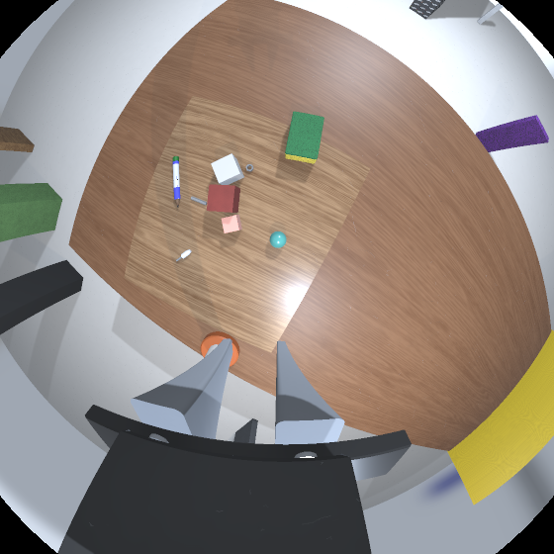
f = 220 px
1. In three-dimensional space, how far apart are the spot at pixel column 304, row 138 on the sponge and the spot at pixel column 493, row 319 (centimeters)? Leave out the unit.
73.8
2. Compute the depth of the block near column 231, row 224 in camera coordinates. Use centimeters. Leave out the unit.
37.4
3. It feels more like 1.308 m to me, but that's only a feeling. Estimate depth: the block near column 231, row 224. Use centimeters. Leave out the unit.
37.4
